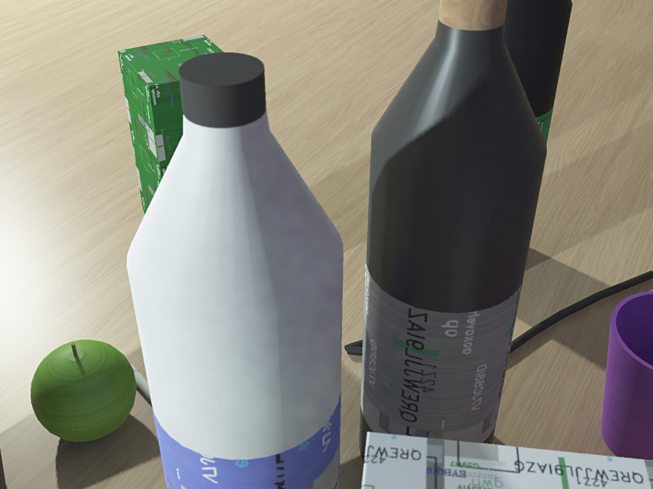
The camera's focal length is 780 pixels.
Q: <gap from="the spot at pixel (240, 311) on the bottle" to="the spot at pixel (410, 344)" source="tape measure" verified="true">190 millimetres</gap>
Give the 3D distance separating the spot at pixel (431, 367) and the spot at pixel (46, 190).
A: The spot at pixel (431, 367) and the spot at pixel (46, 190) are 603 millimetres apart.
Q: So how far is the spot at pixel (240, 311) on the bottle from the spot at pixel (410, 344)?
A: Taking depth into account, the spot at pixel (240, 311) on the bottle and the spot at pixel (410, 344) are 190 millimetres apart.
